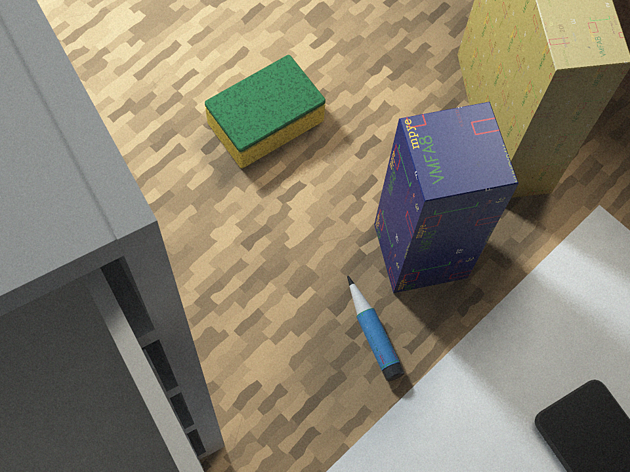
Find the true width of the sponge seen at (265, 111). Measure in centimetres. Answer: ~7.2 cm
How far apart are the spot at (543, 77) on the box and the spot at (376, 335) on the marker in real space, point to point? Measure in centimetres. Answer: ~25.9 cm
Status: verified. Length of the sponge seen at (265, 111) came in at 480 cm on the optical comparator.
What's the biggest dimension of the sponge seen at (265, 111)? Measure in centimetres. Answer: That 480 cm doesn't fit this picture. I'd estimate 10.3 cm.
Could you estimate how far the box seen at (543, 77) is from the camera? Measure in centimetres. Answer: ~69 cm
